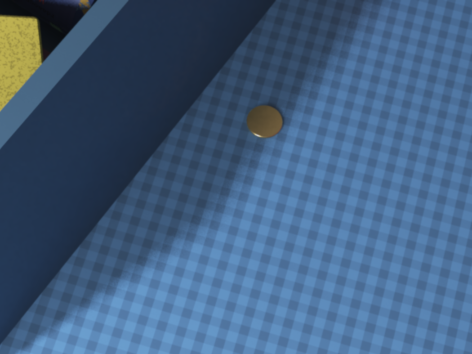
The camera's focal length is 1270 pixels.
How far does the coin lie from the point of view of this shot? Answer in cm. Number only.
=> 87.2
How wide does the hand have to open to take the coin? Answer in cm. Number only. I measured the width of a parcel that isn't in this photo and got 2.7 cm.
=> 2.4
